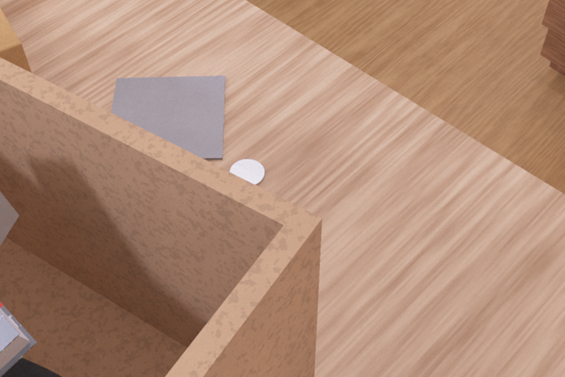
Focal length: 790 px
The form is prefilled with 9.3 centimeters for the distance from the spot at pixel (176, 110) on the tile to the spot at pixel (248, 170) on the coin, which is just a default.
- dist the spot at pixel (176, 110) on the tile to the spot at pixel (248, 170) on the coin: 7.8 centimeters.
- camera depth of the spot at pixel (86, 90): 58 centimeters.
